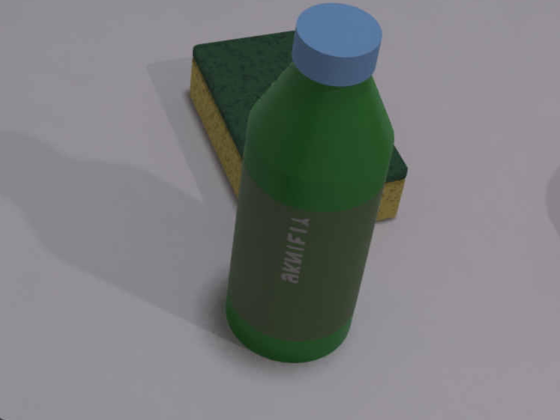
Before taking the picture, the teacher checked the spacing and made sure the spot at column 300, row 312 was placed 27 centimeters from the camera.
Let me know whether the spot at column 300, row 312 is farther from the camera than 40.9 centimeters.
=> No.
